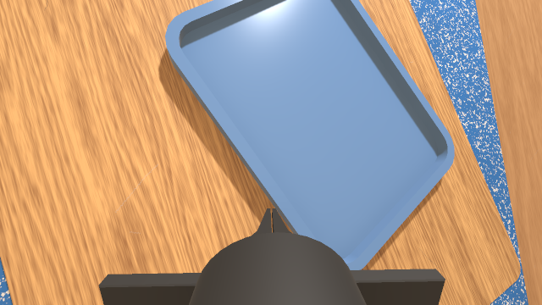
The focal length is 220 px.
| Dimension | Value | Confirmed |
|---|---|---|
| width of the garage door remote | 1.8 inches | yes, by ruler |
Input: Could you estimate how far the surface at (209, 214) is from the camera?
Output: 5.5 inches.
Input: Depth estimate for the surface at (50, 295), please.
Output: 4.4 inches.
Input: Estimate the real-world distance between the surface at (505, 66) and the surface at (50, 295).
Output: 29.8 inches.
